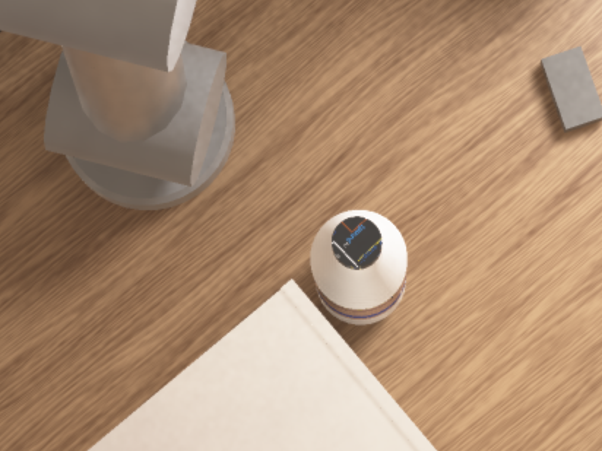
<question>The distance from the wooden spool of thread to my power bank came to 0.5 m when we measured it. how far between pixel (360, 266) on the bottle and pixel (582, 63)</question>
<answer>Around 0.3 m.</answer>
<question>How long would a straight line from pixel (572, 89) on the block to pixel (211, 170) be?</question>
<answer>Around 0.25 m.</answer>
